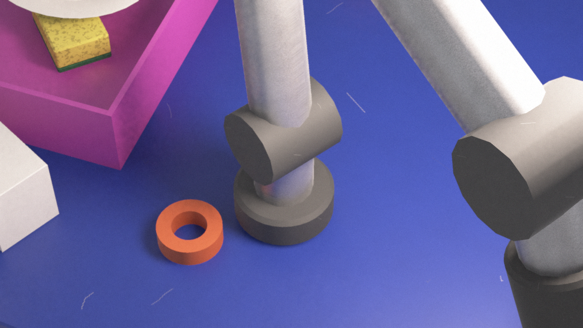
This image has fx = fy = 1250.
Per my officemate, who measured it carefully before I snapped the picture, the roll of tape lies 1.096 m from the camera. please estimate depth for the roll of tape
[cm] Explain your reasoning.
Distance ≈ 109.6 cm (as stated)
Answer: 109.6 cm
